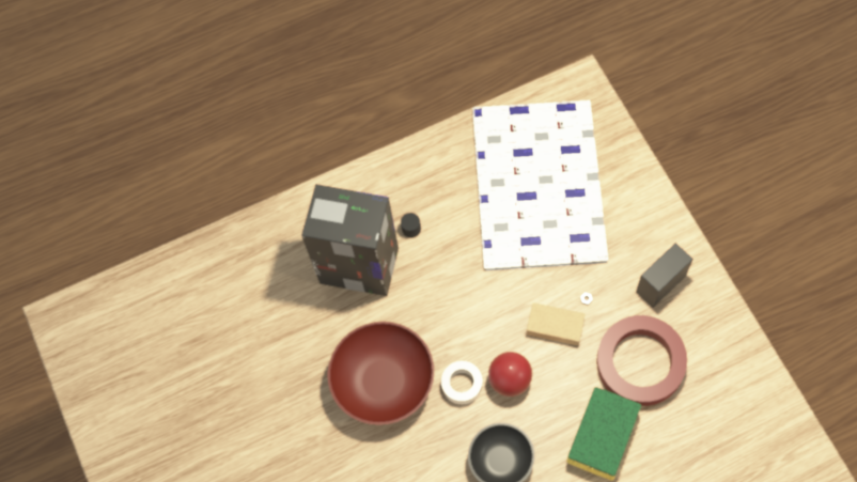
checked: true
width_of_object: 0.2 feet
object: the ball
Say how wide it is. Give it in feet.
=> 0.2 feet
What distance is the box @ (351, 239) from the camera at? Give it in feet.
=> about 5.4 feet
